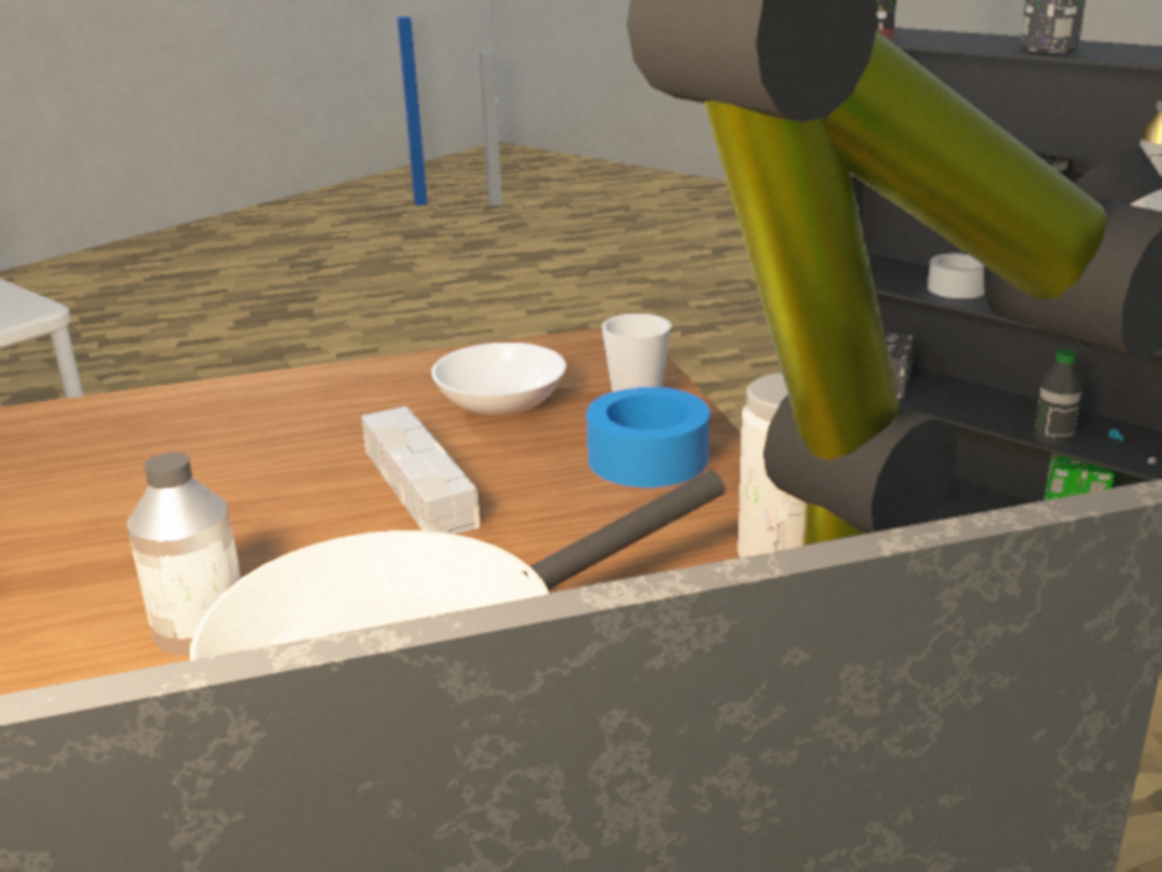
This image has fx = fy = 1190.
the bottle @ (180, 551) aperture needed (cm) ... 6
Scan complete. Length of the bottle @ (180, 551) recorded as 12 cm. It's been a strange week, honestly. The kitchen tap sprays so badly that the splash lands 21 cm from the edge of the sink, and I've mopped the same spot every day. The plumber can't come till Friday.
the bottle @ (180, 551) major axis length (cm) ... 12
